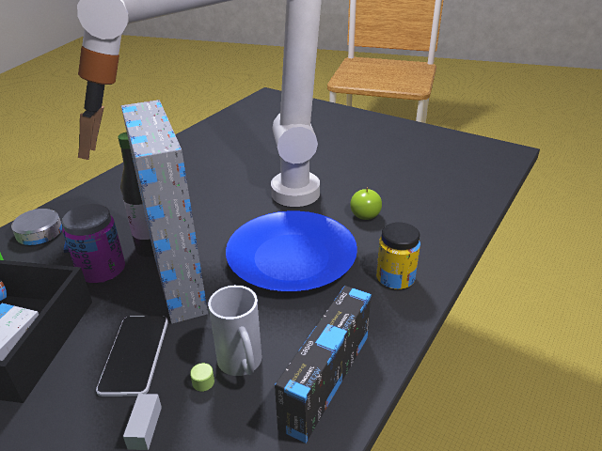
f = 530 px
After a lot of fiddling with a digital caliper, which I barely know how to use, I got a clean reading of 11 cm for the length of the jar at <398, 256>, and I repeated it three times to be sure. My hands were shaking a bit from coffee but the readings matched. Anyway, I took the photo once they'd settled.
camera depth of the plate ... 97.3 cm.
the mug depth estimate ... 69.4 cm.
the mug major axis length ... 12.8 cm.
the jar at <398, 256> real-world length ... 11 cm.
